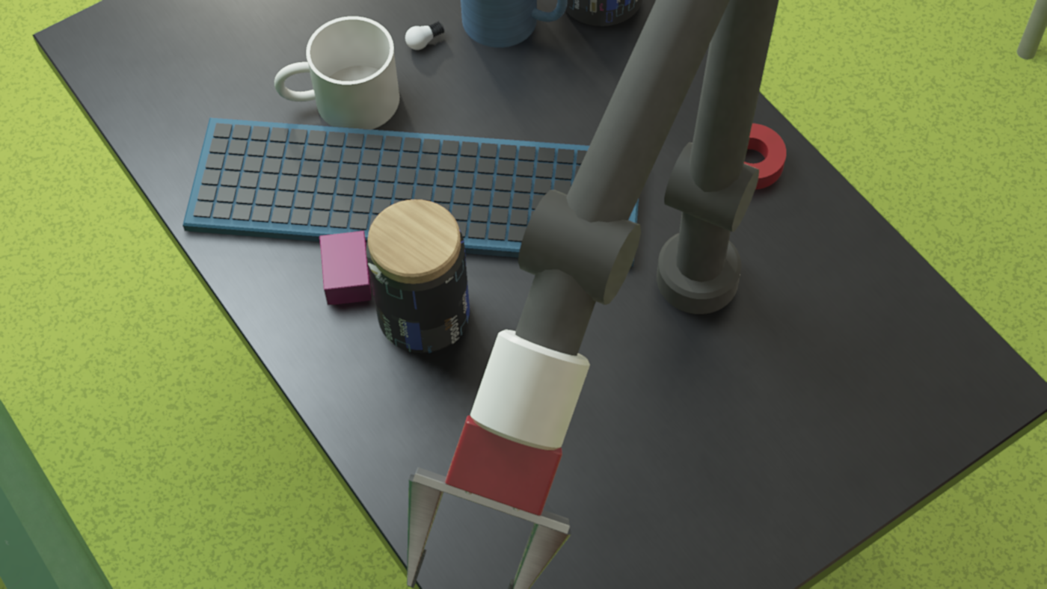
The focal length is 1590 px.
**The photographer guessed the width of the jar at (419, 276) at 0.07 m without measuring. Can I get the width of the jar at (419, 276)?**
0.08 m

